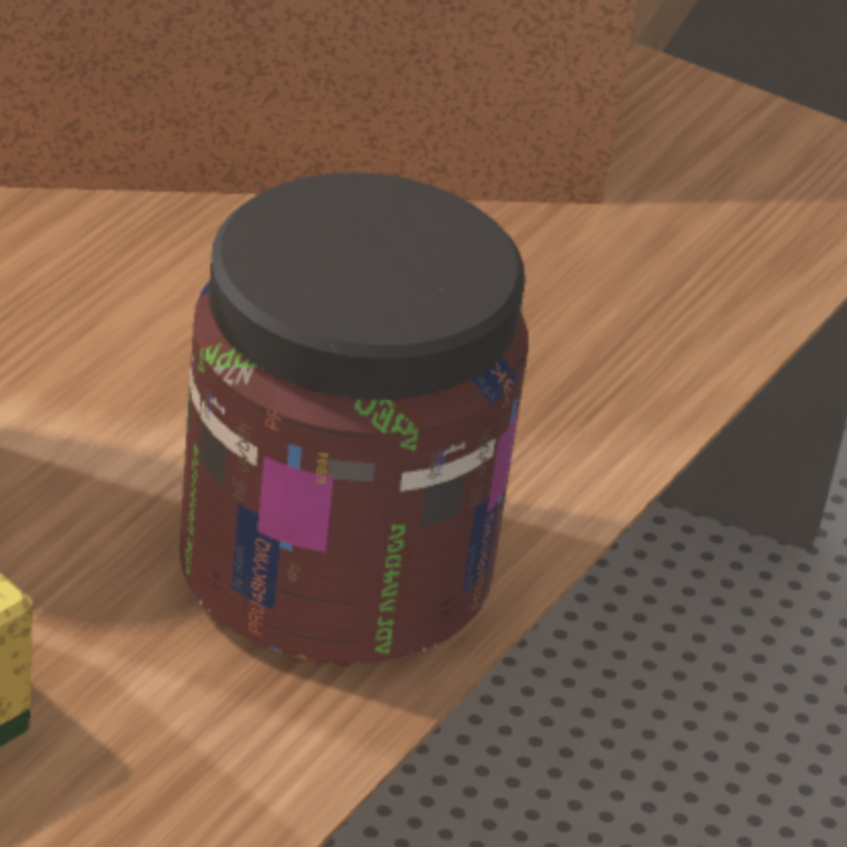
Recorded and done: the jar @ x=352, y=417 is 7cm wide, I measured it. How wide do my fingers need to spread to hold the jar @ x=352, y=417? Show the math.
Real size = 7.0 cm, as given
So the width is 7.0 cm.
